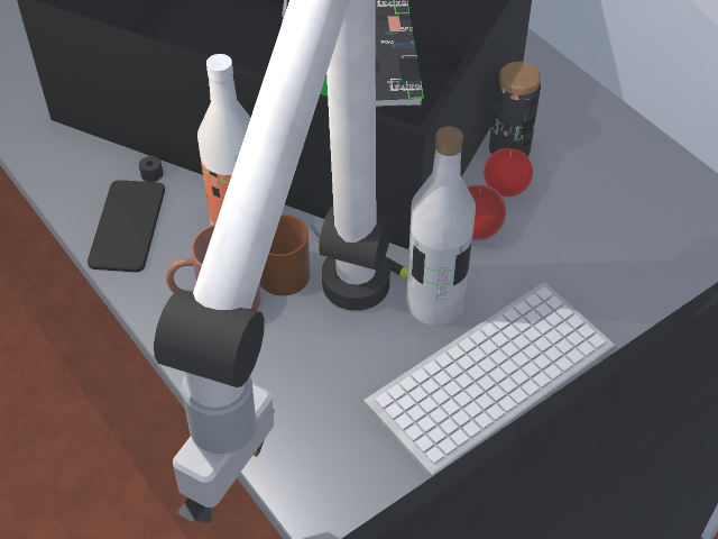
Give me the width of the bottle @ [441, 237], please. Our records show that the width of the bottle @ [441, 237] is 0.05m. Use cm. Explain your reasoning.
True size = 5.0 cm (given)
No estimate is needed, so the answer is 5.0 cm.
